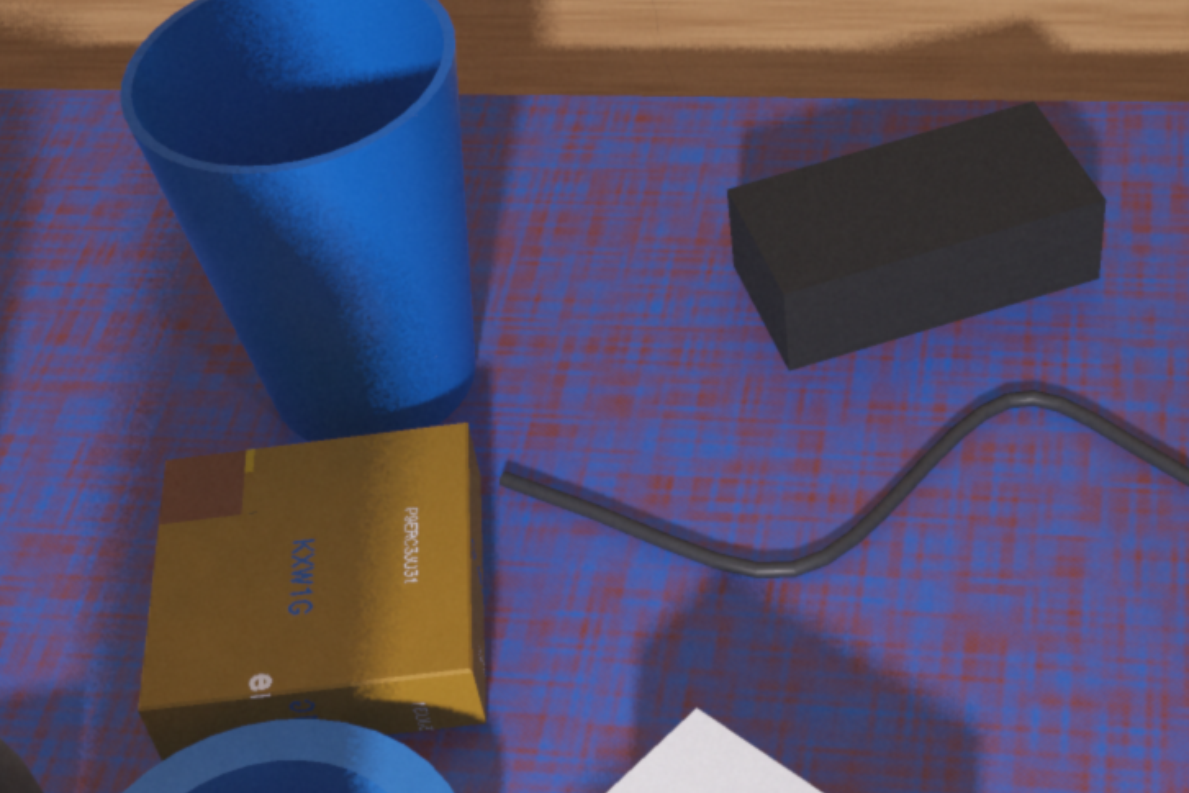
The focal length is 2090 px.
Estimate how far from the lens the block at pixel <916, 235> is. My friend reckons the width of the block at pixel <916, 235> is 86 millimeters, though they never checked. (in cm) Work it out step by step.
True size ≈ 5.9 cm
Edges: (892, 141), (946, 324)
Apparent size = √((946 - 892)² + (324 - 141)²) = 191 px
Distance from the camera = focal length · true size / apparent size = 2090 · 5.9 / 191 = 64.6 cm
